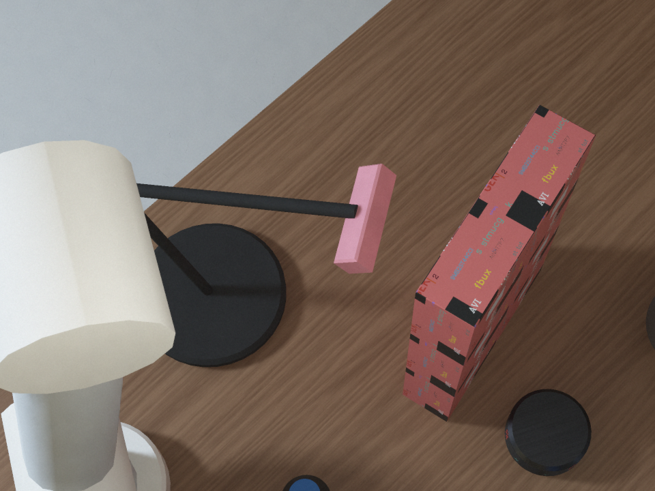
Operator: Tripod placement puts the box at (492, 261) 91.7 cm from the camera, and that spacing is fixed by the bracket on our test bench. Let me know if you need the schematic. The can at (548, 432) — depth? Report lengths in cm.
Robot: 115.6 cm
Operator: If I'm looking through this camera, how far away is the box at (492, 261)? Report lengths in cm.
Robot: 91.7 cm
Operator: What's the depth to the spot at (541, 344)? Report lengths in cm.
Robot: 122.7 cm
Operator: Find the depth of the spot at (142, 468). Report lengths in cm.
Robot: 115.6 cm
